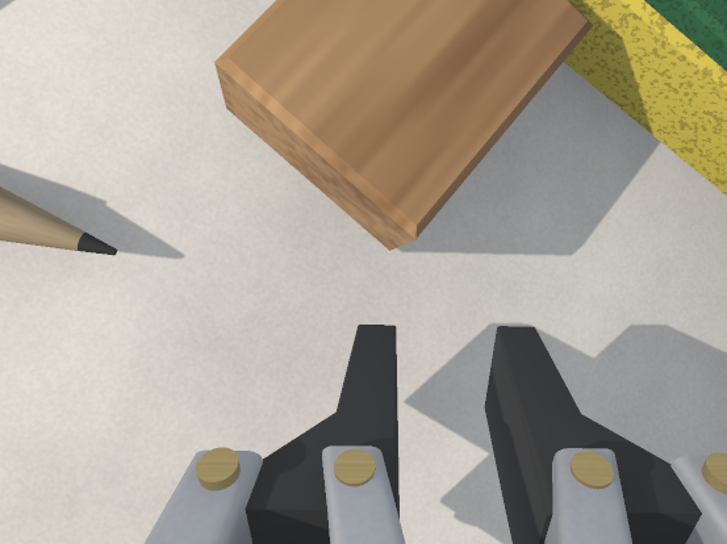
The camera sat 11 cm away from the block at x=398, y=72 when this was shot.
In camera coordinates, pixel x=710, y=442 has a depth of 15 cm.
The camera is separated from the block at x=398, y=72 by 11 cm.
